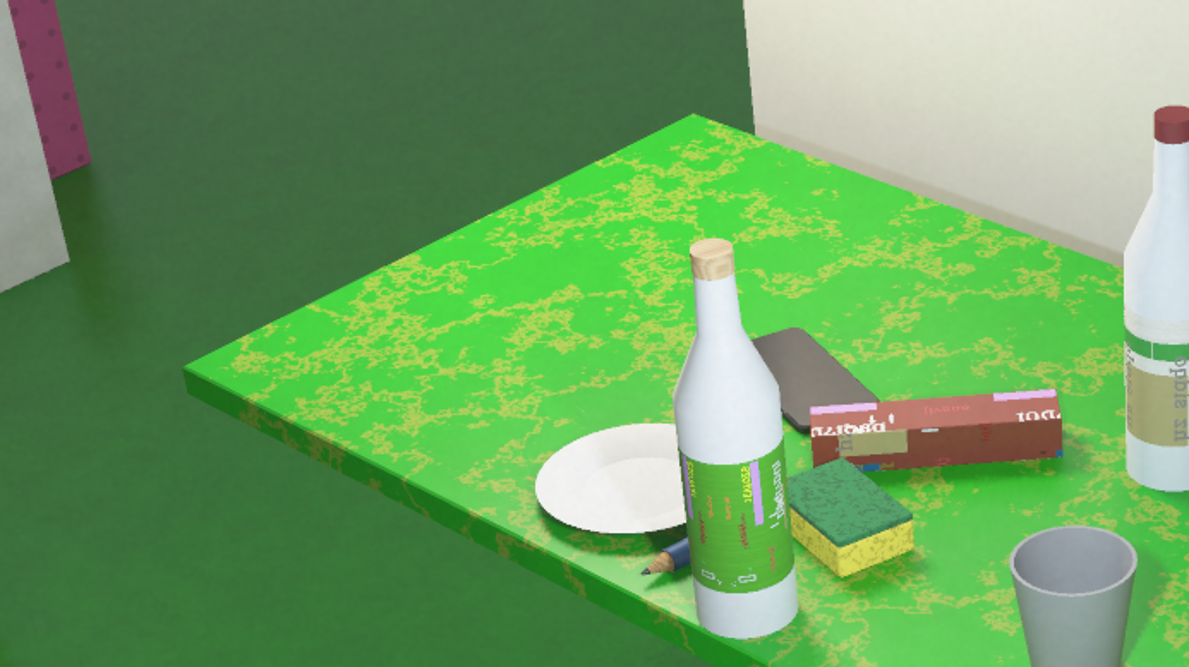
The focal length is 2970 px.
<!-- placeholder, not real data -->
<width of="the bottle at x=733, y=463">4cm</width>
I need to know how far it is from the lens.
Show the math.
True size ~ 7.3 cm
Edge pixels: (678, 443), (781, 433)
Size in pixels = sqrt((781 - 678)**2 + (443 - 433)**2) = 103 px
Depth = focal length * true size / size in pixels = 2970 * 7.3 / 103 = 210.5 cm
